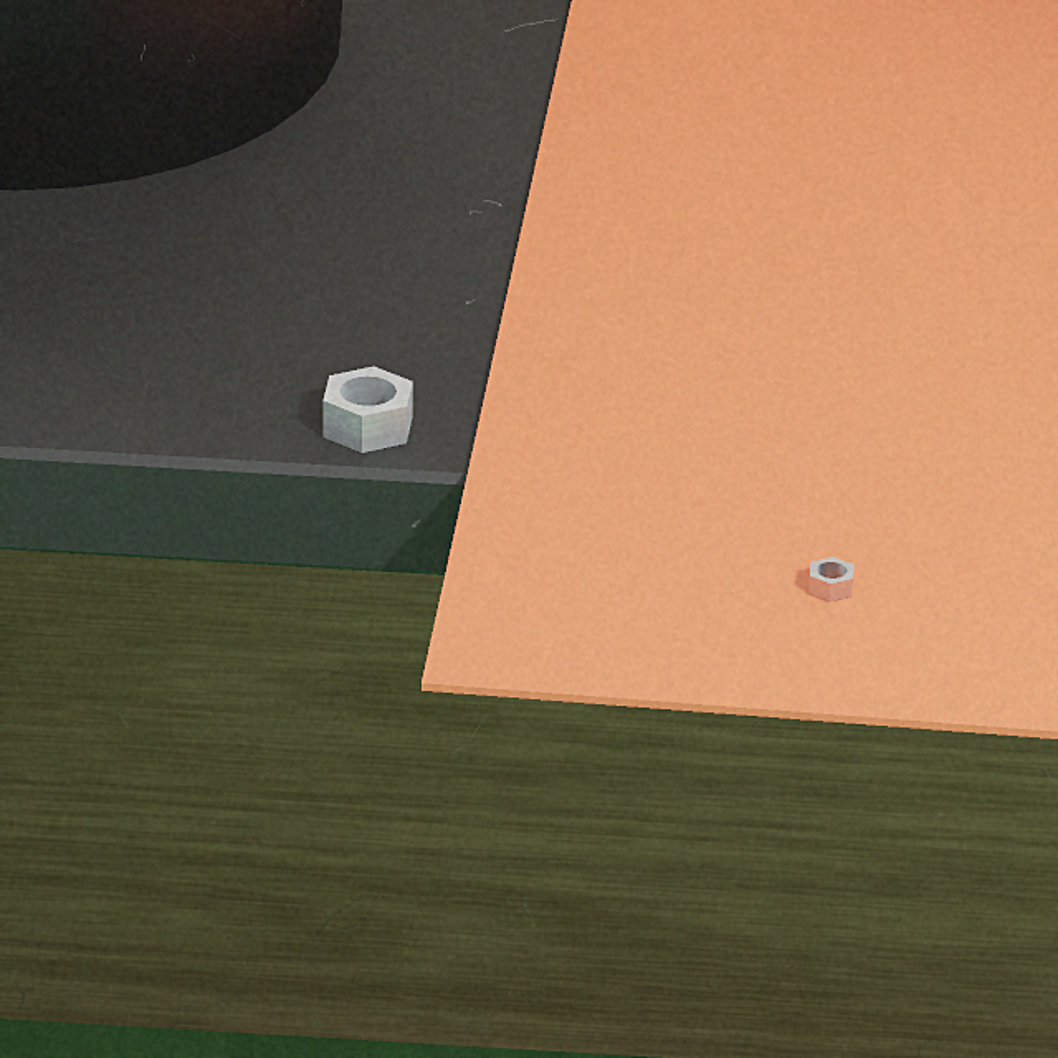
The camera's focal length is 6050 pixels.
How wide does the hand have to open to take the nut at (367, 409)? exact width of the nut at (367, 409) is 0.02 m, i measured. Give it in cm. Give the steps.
True span ≈ 2.0 cm (given)
So the width is 2.0 cm.
